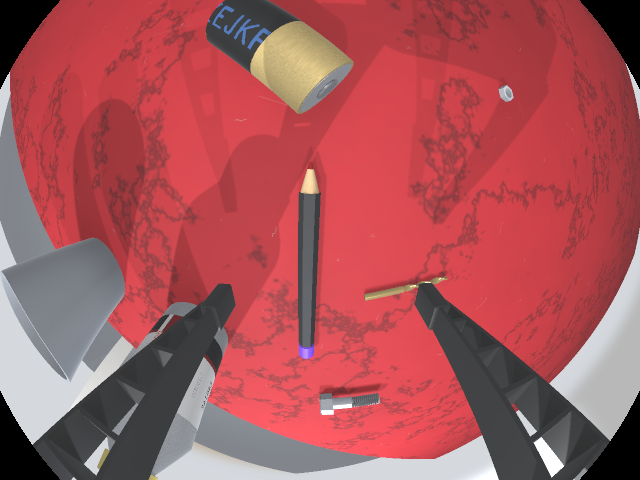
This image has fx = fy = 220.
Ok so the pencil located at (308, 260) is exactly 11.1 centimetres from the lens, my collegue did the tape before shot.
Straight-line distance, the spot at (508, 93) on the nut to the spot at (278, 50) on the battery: 14.5 centimetres.
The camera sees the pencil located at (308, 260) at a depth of 11.1 centimetres.
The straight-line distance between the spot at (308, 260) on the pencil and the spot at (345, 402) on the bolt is 14.9 centimetres.
